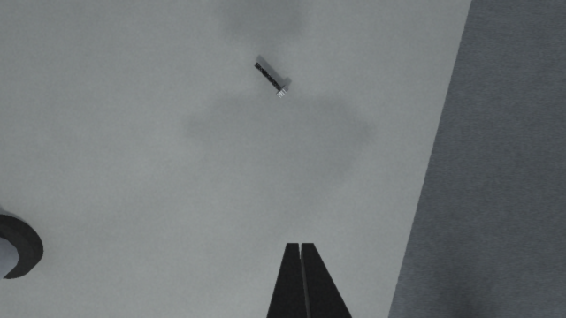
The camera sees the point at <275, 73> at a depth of 0.345 meters.
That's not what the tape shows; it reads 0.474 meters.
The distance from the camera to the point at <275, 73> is 0.474 meters.
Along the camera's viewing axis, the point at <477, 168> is 1.826 meters out.
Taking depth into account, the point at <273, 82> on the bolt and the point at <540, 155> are 2.002 meters apart.
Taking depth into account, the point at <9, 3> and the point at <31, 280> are 0.494 meters apart.
